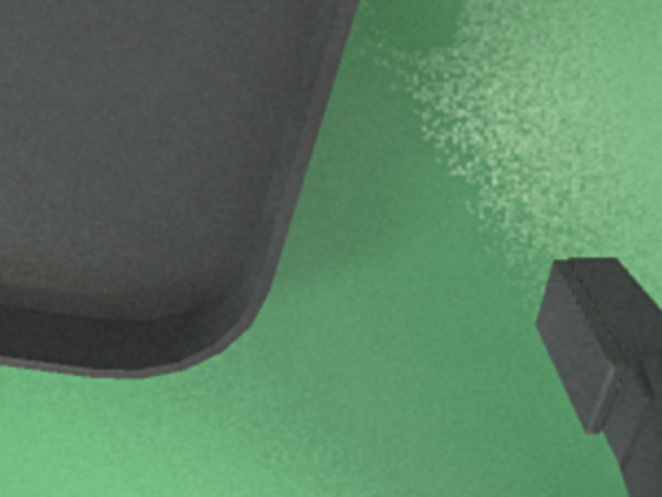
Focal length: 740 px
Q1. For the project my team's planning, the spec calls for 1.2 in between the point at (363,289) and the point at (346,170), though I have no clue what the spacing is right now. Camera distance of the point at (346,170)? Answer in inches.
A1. Roughly 6.5 in.

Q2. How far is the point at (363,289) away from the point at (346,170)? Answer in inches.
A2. Roughly 1.4 in.

